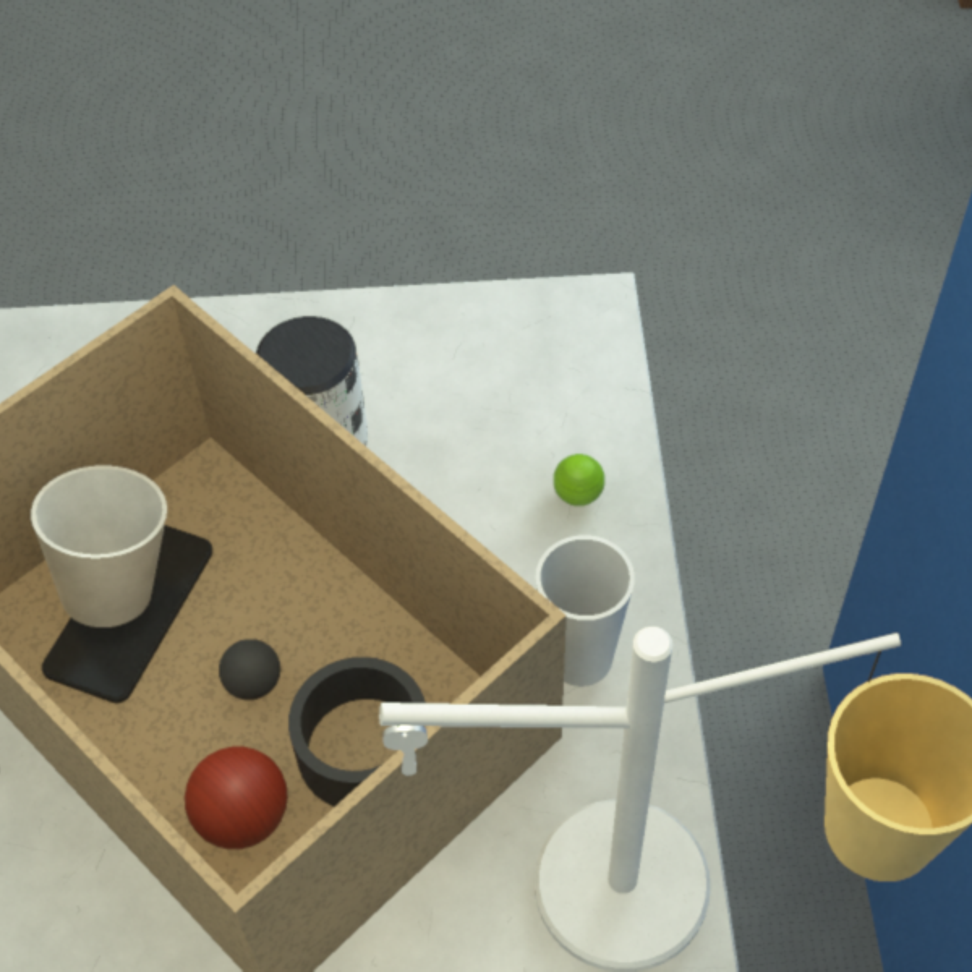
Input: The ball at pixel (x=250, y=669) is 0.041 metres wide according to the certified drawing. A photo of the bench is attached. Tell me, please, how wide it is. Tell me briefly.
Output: 0.041 metres wide.
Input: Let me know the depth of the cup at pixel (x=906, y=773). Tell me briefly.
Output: That's 0.924 metres.
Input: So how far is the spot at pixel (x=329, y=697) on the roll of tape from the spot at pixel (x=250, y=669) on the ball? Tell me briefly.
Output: Straight line: 0.058 metres.
